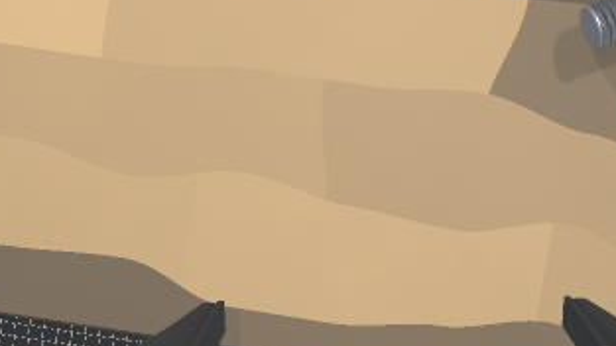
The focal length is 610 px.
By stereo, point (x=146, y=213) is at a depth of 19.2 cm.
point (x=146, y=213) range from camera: 19.2 cm.
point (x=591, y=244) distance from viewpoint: 17.9 cm.
